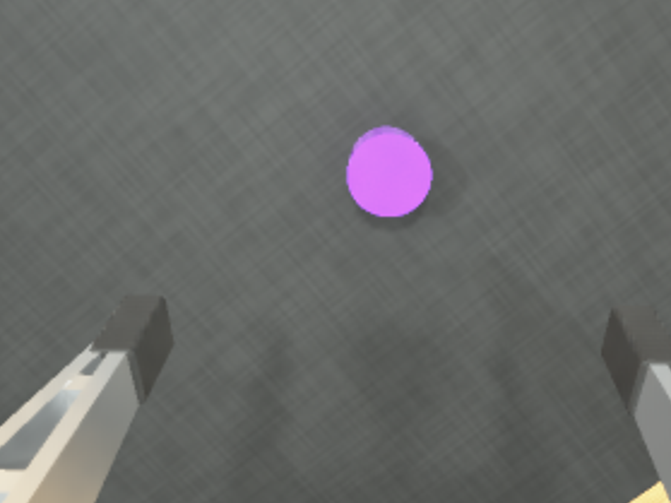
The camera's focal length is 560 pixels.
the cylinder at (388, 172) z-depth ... 22 centimetres
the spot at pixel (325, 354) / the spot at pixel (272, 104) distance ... 12 centimetres
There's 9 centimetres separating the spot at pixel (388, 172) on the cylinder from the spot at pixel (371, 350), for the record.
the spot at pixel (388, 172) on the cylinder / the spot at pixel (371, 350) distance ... 9 centimetres
